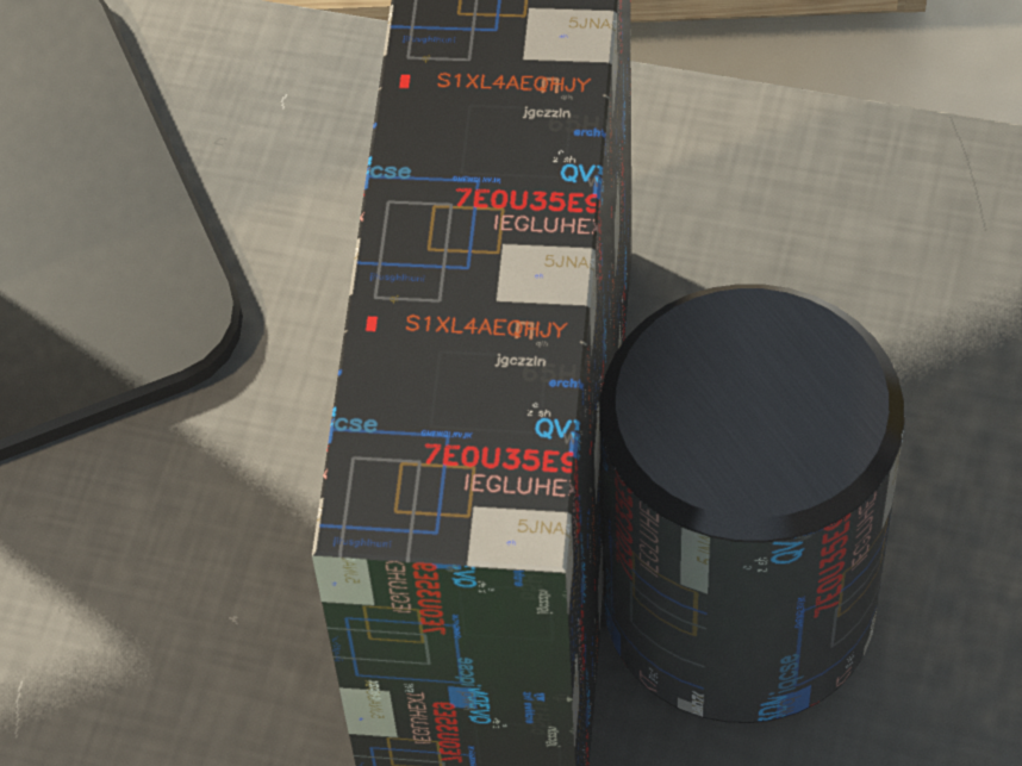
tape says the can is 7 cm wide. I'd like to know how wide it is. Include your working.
Actual span: about 7.0 cm (from the question)
There's nothing to calculate: the width is 7.0 cm.
